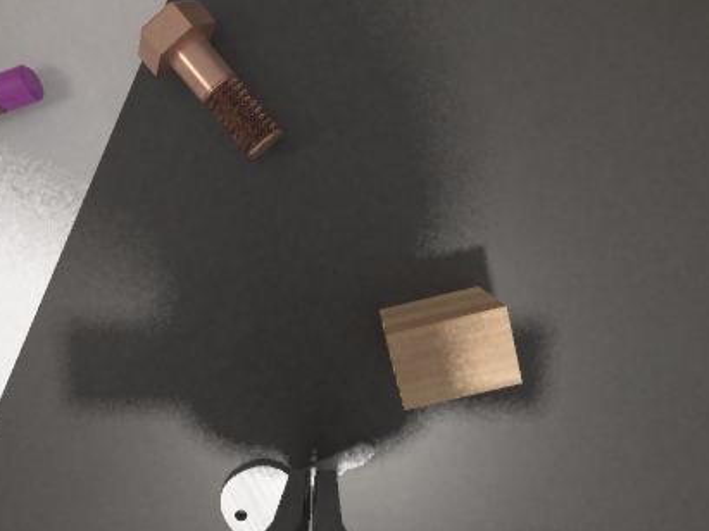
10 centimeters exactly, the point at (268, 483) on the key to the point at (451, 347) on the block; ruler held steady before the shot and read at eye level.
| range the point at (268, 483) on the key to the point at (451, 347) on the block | 10 centimeters |
